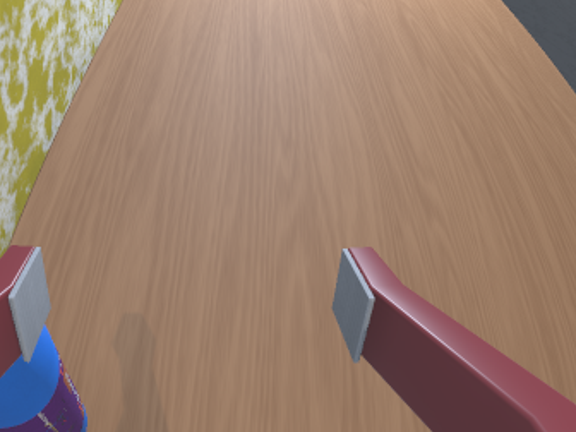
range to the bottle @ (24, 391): 0.134 m.
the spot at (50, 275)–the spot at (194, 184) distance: 0.125 m.
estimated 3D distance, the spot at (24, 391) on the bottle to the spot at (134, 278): 0.155 m.
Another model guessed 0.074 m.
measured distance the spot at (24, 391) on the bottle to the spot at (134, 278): 0.155 m.
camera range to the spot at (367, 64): 0.51 m.
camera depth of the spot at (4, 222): 0.416 m.
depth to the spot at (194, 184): 0.347 m.
